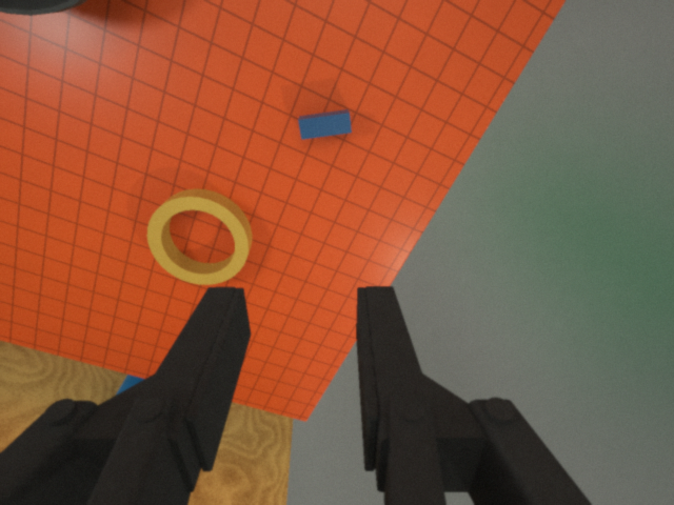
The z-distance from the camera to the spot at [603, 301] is 138.6 centimeters.
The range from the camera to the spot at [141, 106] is 35 centimeters.
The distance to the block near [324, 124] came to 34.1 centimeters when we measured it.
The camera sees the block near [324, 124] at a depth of 34.1 centimeters.
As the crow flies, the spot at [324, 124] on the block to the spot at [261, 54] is 8.3 centimeters.
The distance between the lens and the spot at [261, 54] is 33.3 centimeters.
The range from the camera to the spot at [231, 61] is 33.5 centimeters.
